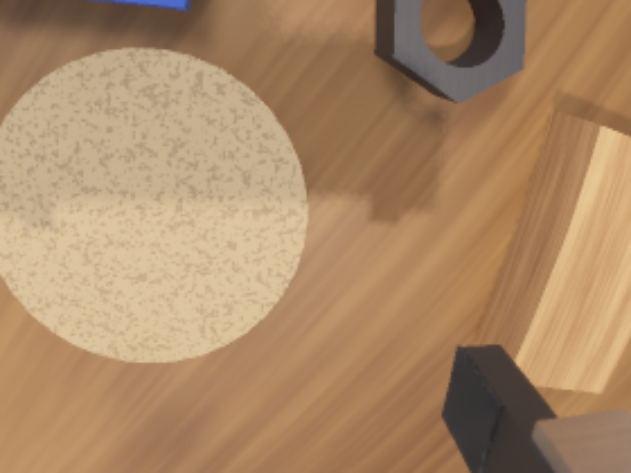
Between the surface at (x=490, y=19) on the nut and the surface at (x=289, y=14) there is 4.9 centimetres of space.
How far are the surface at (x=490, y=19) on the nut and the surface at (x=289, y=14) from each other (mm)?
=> The 3D distance between the surface at (x=490, y=19) on the nut and the surface at (x=289, y=14) comes to 49 millimetres.
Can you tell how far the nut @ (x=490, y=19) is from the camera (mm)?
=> Along the camera's viewing axis, the nut @ (x=490, y=19) is 129 millimetres out.
